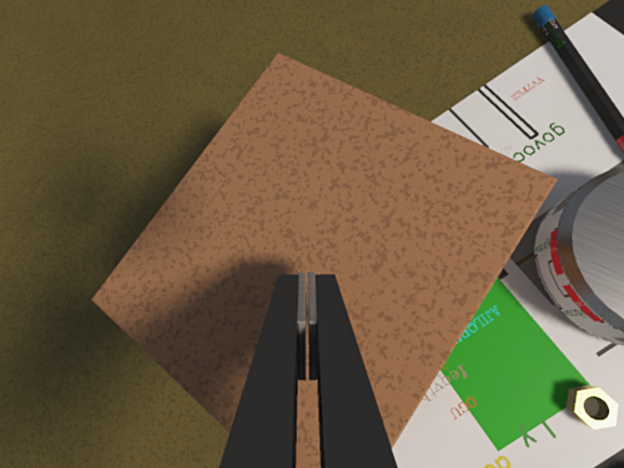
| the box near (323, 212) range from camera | 4.8 in. |
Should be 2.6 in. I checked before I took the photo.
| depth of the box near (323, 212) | 2.6 in. |
